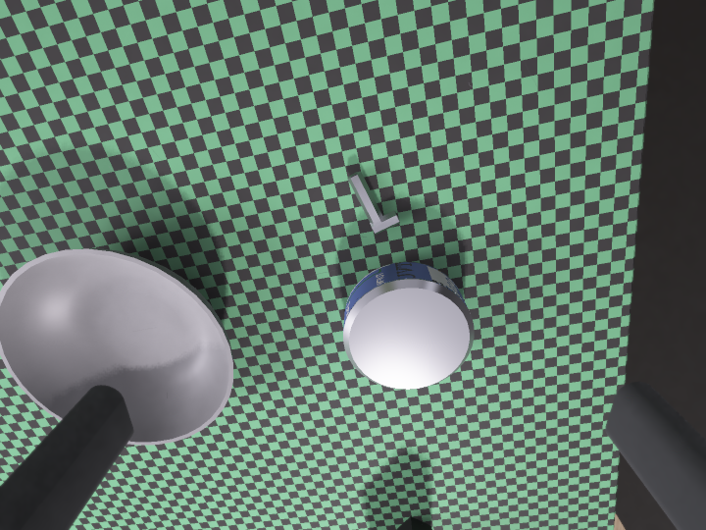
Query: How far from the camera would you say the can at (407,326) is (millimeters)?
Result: roughly 243 mm
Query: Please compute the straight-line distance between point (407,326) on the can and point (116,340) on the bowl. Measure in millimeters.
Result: roughly 218 mm
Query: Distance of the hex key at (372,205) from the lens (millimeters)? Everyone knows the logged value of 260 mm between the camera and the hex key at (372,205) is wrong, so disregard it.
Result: roughly 241 mm
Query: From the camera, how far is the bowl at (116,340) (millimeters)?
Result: roughly 291 mm
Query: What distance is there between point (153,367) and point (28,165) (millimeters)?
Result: roughly 161 mm
